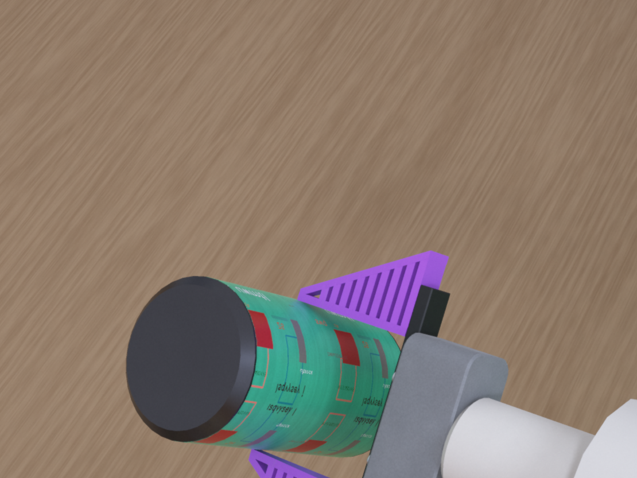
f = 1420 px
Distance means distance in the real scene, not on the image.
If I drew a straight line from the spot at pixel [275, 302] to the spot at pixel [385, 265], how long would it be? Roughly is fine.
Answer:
0.05 m.
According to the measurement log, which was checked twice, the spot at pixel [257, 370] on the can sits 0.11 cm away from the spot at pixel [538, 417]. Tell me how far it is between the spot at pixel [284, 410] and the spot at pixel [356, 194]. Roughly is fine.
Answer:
1.59 m.
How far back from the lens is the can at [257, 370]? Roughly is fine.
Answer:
0.54 m.
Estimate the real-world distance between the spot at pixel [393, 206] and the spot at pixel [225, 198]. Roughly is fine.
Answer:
0.25 m.
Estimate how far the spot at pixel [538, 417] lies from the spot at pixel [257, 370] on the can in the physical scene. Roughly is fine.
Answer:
Roughly 0.11 m. The 0.11 cm figure must have the wrong number or unit.
